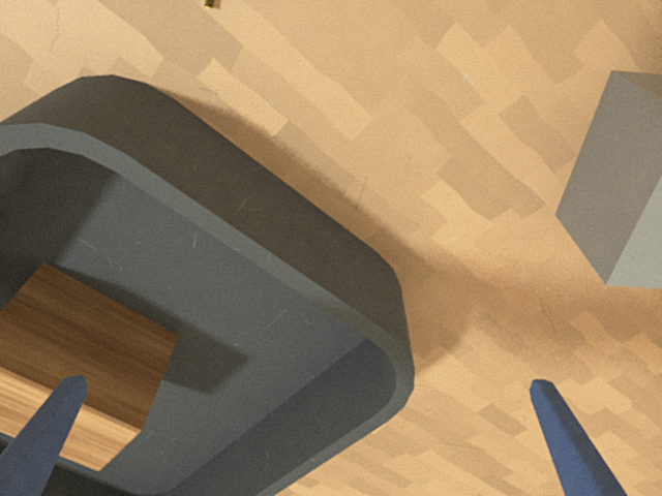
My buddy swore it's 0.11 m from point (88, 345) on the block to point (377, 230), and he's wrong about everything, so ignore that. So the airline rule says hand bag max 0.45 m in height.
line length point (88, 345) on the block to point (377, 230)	0.123 m
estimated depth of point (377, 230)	0.195 m
